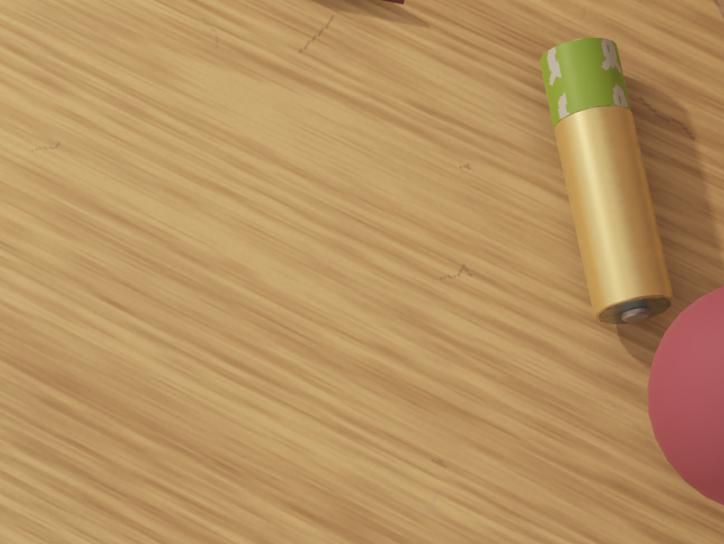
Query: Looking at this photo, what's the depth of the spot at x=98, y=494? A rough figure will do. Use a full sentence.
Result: The z-distance from the camera to the spot at x=98, y=494 is 20 inches.
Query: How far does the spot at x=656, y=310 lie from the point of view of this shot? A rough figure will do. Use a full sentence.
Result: The z-distance from the camera to the spot at x=656, y=310 is 20 inches.
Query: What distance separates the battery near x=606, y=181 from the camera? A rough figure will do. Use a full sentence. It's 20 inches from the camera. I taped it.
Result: The distance between the lens and the battery near x=606, y=181 is 20 inches.
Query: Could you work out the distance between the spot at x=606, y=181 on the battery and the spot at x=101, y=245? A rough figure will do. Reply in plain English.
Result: Straight-line distance, the spot at x=606, y=181 on the battery to the spot at x=101, y=245: 4 inches.
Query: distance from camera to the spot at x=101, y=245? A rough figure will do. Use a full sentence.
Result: The spot at x=101, y=245 sits 20 inches from the camera.
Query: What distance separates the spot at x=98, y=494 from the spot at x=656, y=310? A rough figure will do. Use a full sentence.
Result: The vector from the spot at x=98, y=494 to the spot at x=656, y=310 has a length of 4 inches.
